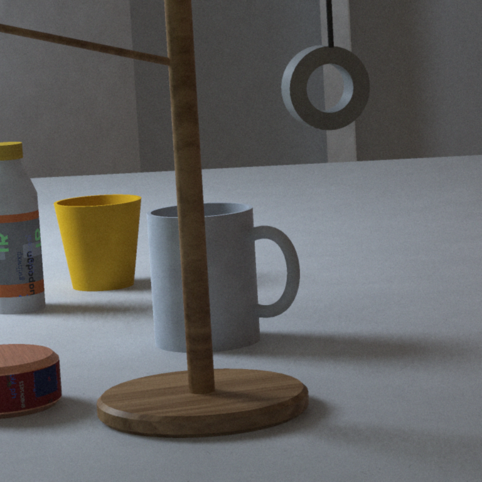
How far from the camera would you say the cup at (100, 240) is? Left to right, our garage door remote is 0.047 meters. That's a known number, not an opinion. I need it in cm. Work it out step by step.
Real size ≈ 6.8 cm
Edge pixels: (63, 242), (137, 242)
Apparent size = 137 - 63 = 74 px
Focal length ≈ 1900 px
Depth = focal length · real size / apparent size = 1900 · 6.8 / 74 = 174.6 cm
